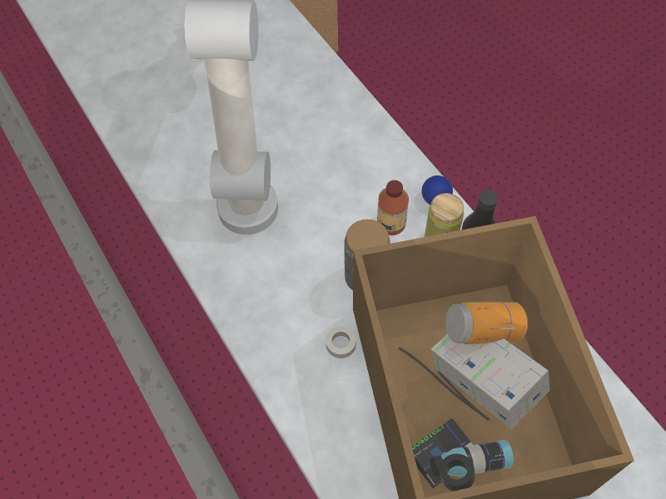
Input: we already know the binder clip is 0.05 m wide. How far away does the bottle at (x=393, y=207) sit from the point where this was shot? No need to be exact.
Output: 1.38 m
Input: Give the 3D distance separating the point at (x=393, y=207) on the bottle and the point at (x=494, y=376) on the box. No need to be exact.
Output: 0.38 m
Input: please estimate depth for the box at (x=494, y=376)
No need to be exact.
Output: 1.15 m
